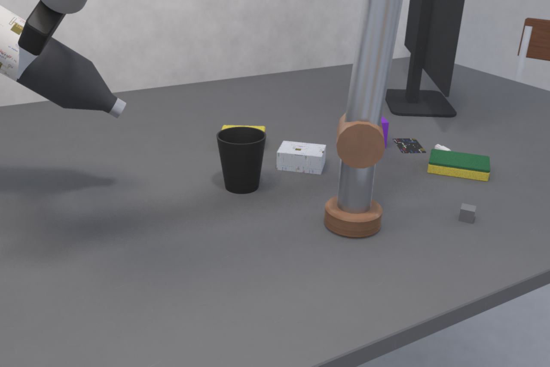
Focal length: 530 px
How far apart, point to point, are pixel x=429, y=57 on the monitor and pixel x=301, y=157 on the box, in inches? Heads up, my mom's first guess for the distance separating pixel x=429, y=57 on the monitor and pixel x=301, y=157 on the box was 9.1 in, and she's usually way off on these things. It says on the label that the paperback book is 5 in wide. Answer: 20.4
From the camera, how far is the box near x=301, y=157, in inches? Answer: 40.9
